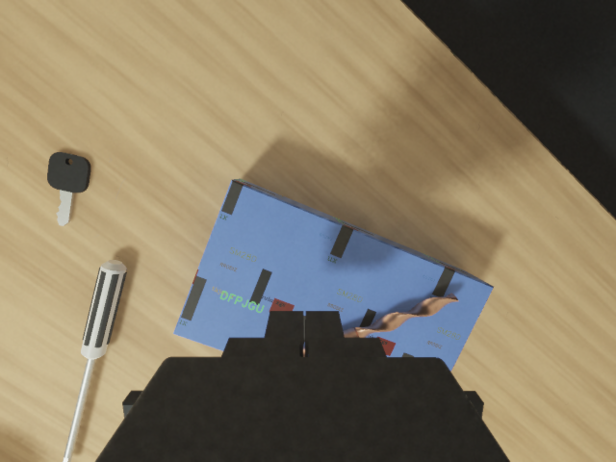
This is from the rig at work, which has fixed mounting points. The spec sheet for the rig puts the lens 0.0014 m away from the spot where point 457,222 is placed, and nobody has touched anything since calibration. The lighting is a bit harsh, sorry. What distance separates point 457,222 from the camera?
I think there's been a mix-up: it looks like 0.218 m, not 0.0014 m.
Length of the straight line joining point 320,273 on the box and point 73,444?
0.194 m.
